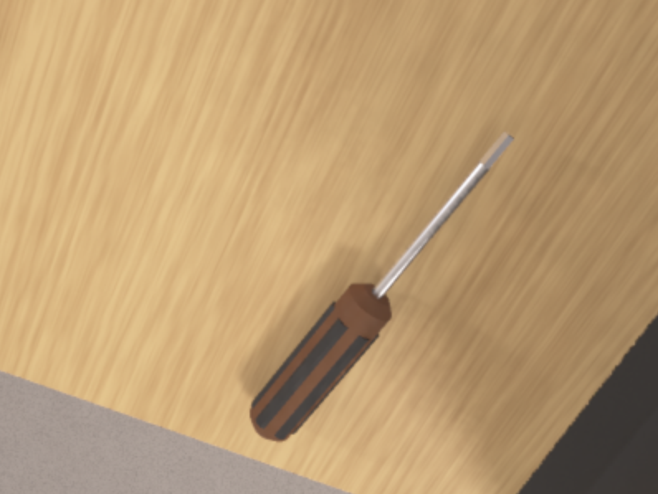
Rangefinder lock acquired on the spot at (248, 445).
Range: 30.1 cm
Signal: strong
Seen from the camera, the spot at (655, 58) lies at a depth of 22.8 cm.
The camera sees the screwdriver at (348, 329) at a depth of 25.3 cm.
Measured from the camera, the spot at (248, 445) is 30.1 cm away.
